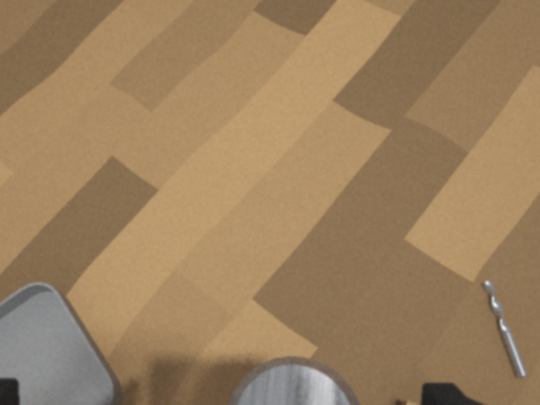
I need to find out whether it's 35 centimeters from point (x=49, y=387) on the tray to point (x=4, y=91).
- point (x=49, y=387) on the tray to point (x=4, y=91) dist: 25.6 centimeters
